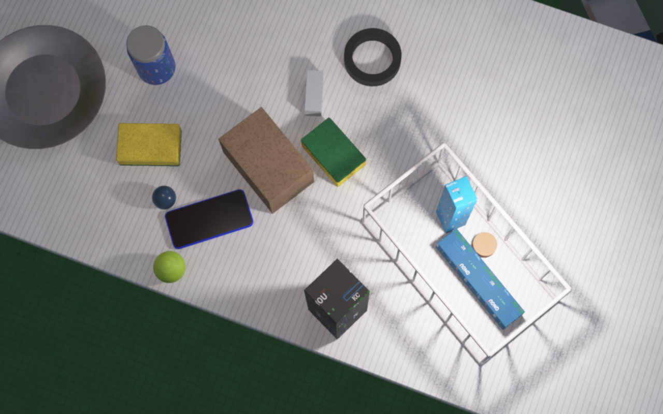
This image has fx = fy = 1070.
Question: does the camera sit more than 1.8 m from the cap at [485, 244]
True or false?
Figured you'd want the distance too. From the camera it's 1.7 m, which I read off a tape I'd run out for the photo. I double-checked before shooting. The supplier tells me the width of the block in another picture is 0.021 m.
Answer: false

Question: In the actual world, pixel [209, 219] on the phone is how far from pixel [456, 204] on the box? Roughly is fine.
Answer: 0.4 m

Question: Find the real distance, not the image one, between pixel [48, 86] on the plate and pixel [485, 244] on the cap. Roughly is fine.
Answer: 0.8 m

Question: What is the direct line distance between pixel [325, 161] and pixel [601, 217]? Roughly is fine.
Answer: 0.5 m

